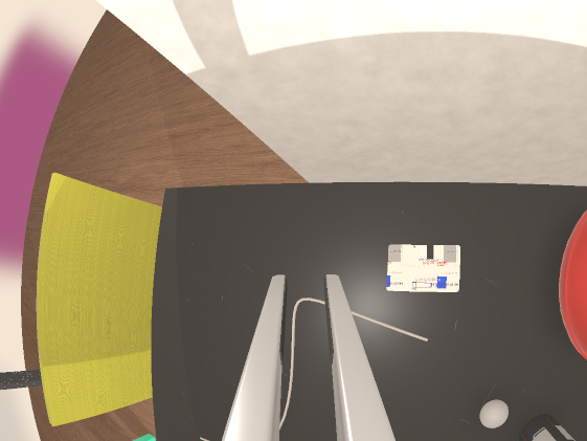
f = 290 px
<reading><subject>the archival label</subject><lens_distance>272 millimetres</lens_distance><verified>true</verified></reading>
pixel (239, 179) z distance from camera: 1477 millimetres
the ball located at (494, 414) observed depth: 208 millimetres
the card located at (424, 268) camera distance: 300 millimetres
